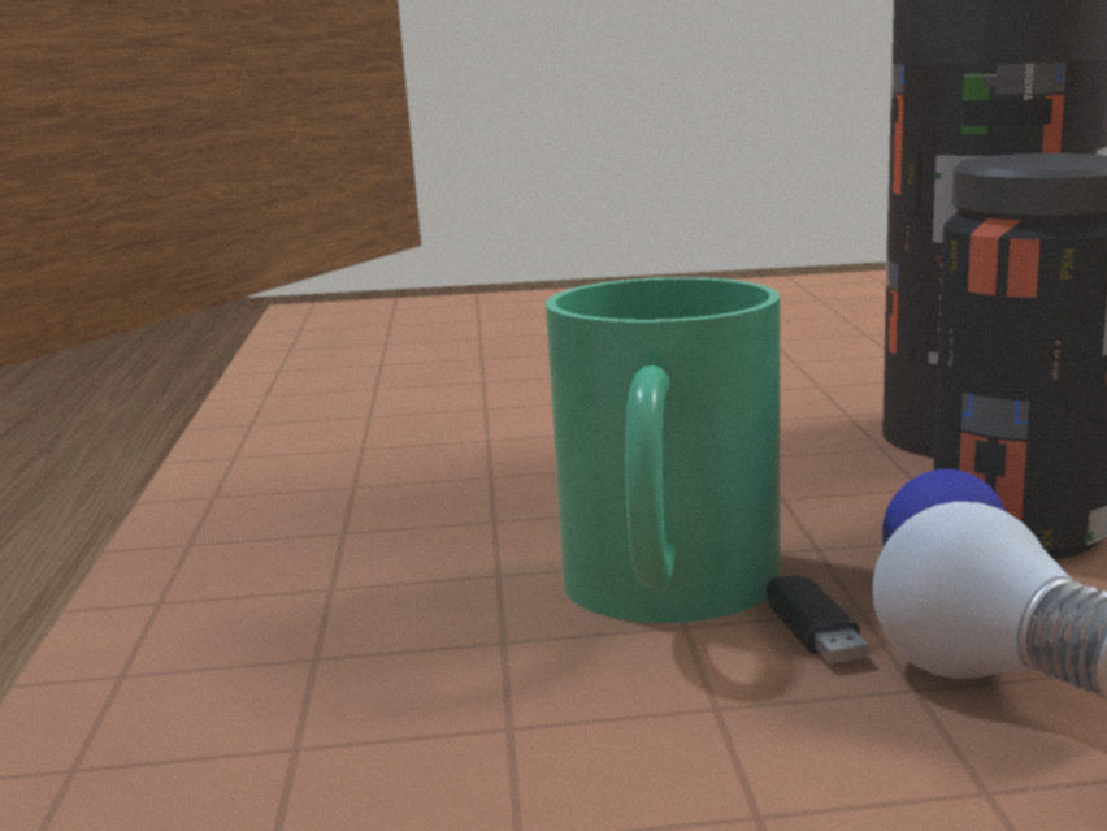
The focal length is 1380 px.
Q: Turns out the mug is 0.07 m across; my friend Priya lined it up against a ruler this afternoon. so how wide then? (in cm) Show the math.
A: Real size: about 7.0 cm (your figure)
Answer: 7.0 cm
